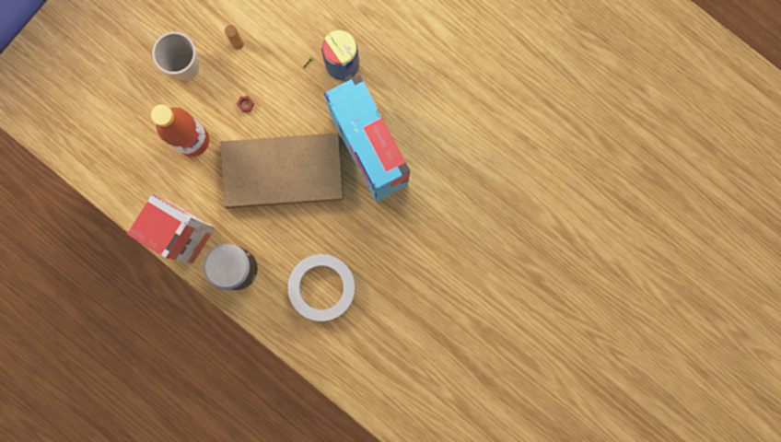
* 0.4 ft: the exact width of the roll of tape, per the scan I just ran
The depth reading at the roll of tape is 5.9 ft.
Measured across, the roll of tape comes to 0.4 ft.
